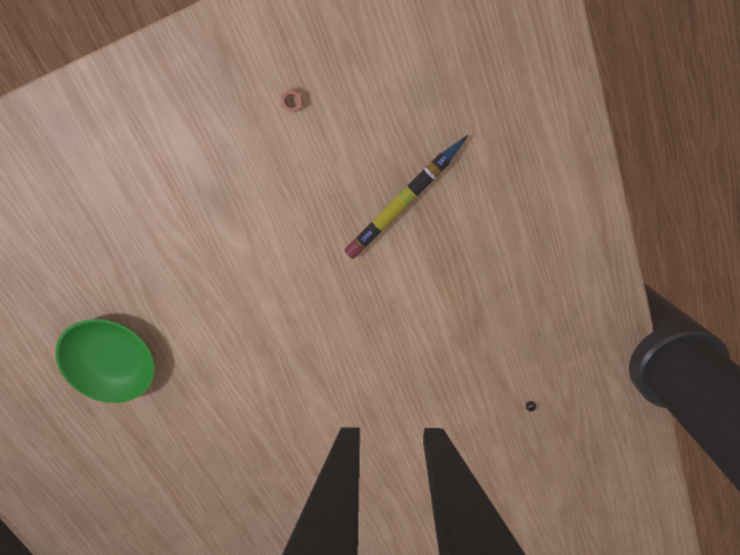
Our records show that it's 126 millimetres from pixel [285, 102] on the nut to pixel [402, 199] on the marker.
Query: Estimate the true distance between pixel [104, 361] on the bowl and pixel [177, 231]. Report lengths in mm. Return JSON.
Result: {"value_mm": 162}
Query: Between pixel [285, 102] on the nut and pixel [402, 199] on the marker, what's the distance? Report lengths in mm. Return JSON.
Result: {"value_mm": 126}
